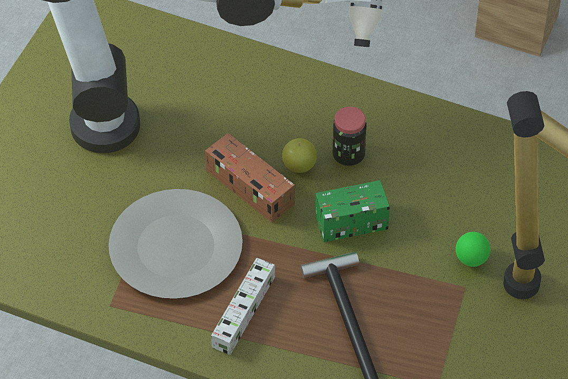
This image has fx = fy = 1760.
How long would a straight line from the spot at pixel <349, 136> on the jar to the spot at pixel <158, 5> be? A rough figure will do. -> Approx. 5 ft.
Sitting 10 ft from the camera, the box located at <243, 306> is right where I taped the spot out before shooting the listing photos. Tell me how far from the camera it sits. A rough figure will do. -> 10 ft.
